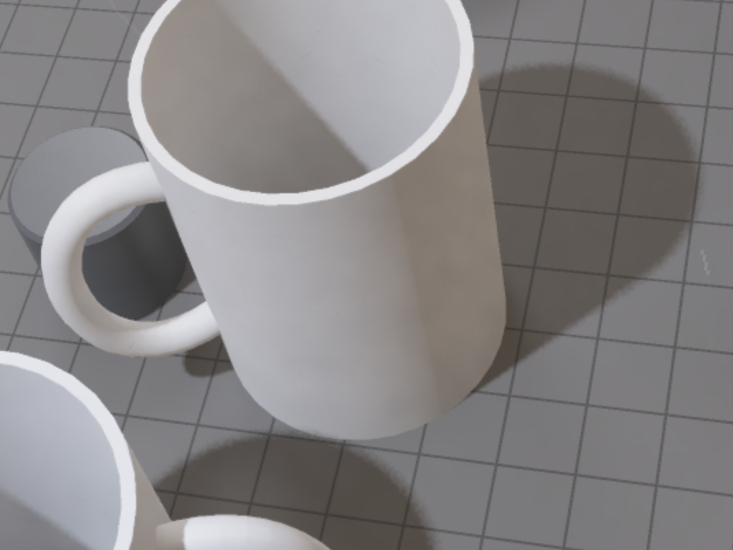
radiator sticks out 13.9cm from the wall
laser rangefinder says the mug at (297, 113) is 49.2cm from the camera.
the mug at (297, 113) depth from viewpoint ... 49.2cm
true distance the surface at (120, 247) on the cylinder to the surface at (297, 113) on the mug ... 6.7cm
